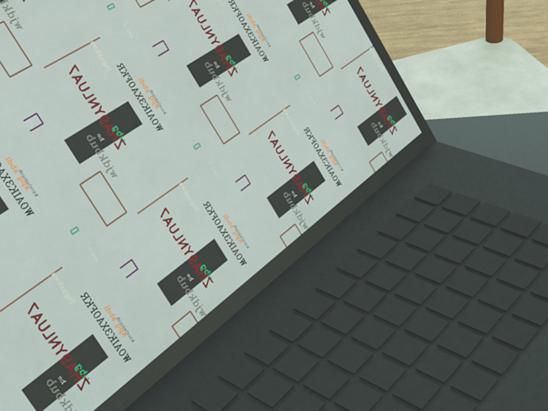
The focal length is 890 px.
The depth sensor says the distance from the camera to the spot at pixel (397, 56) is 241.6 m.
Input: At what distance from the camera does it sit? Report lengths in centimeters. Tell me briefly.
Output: 241.6 m can't be right. It looks like about 241.6cm.
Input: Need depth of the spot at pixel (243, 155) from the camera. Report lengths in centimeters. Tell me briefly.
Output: It's about 48.7cm away.
